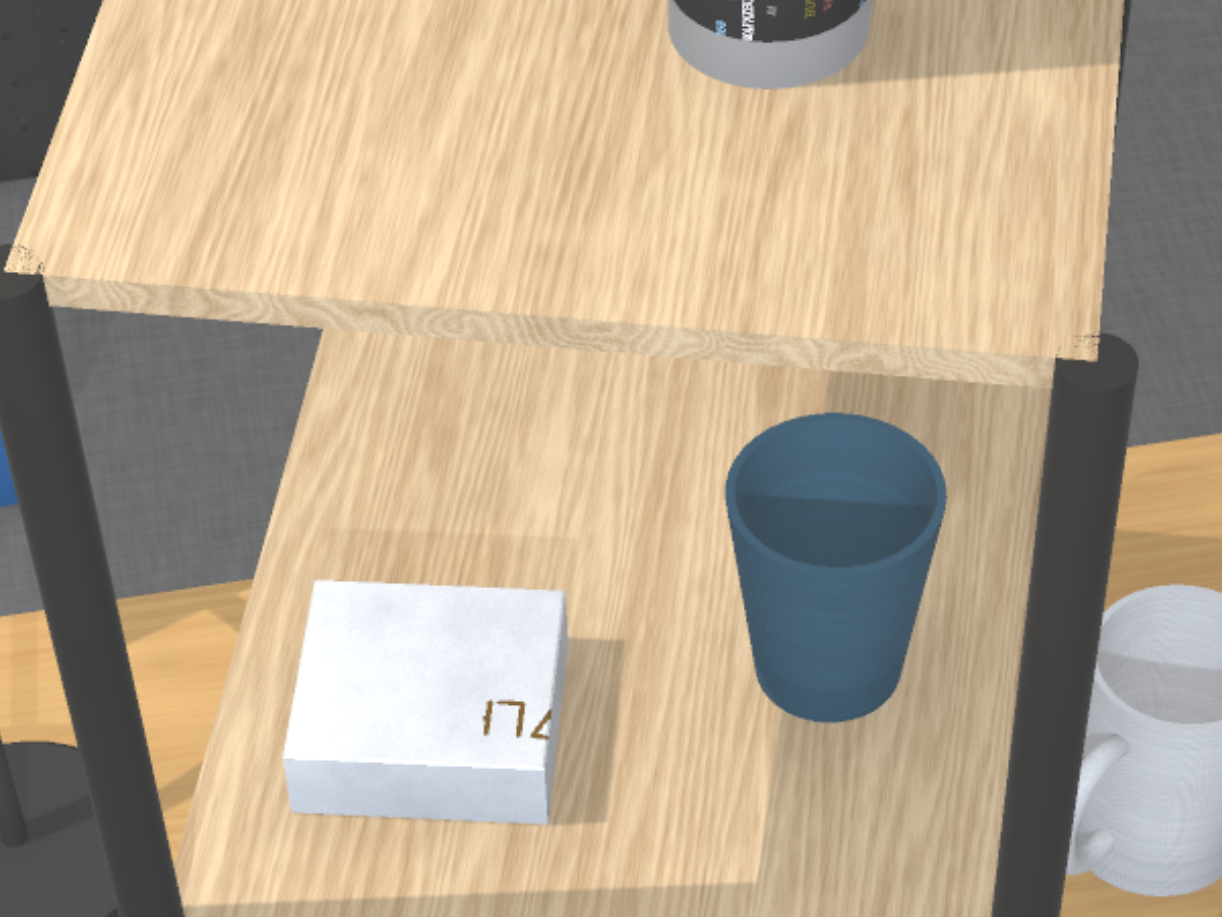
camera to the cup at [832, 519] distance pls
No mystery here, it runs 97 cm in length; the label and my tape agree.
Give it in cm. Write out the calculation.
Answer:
97 cm can't be right, so I'll go by the picture.
True span: about 9.7 cm
Edge pixels: (779, 705), (857, 415)
Span in the image = sqrt((857 - 779)^2 + (705 - 415)^2) = 300 px
Focal length: about 3280 px
Depth = focal length * true span / span in the image = 3280 * 9.7 / 300 = 106.1 cm
